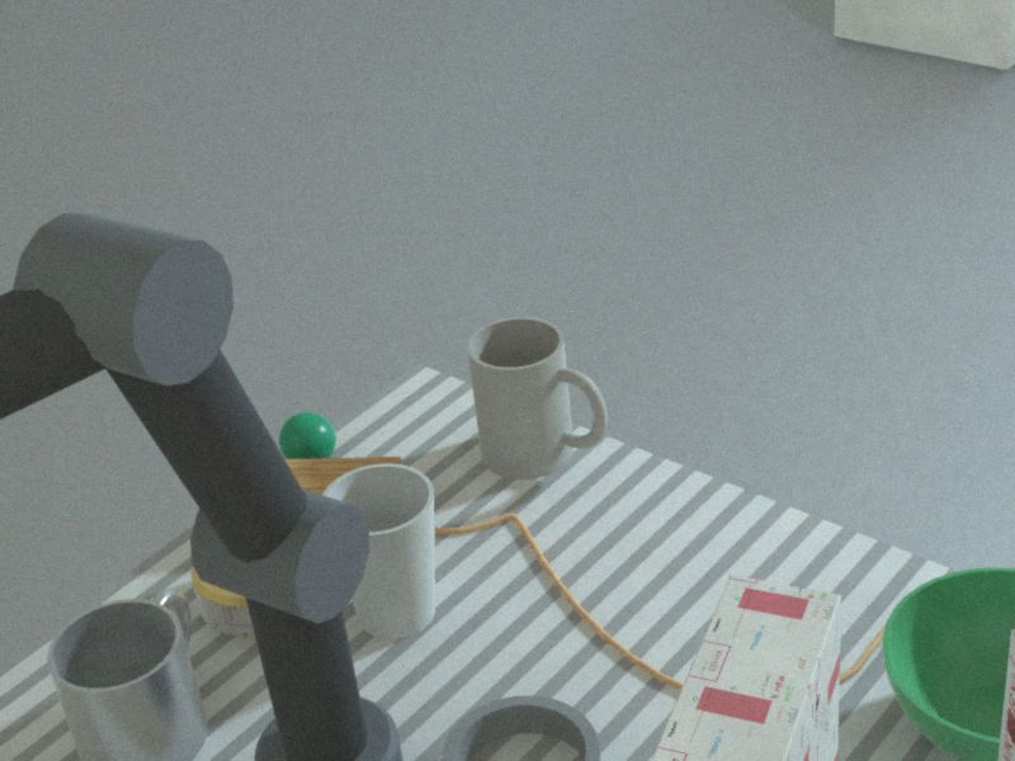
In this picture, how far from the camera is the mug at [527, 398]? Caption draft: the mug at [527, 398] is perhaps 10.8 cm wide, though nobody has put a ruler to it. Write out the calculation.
Actual span ≈ 9.1 cm
Edges: (474, 404), (596, 388)
Span in pixels = √((596 − 474)² + (404 − 388)²) = 123 px
Focal length ≈ 1630 px
Depth = focal length × actual span ÷ span in pixels = 1630 × 9.1 ÷ 123 = 120.6 cm
